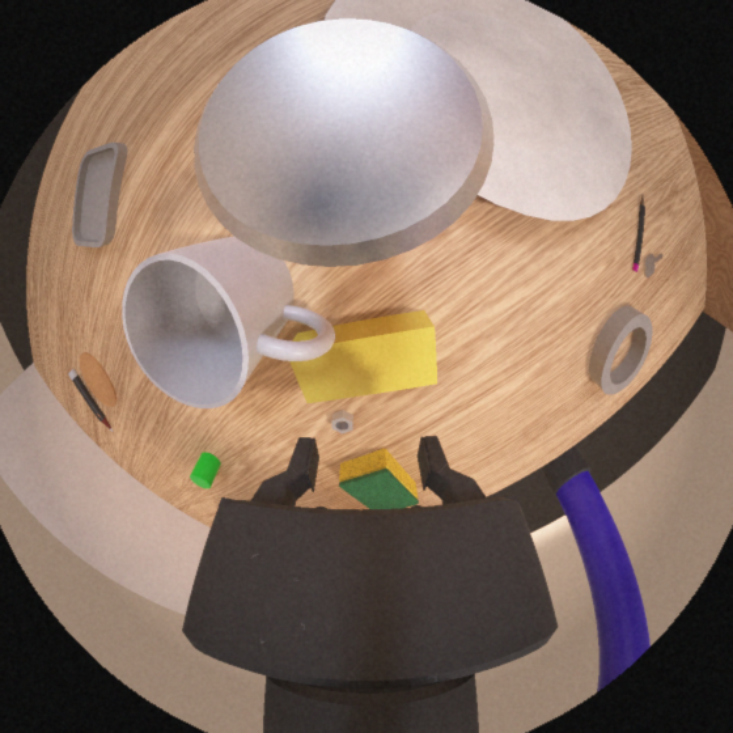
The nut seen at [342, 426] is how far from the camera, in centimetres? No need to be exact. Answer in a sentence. The z-distance from the camera to the nut seen at [342, 426] is 23 cm.
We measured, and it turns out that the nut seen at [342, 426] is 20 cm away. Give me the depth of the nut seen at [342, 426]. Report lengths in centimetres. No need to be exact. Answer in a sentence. The depth of the nut seen at [342, 426] is 20 cm.
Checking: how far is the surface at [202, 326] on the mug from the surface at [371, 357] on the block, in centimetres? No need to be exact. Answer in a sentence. A straight line from the surface at [202, 326] on the mug to the surface at [371, 357] on the block would be 12 cm long.
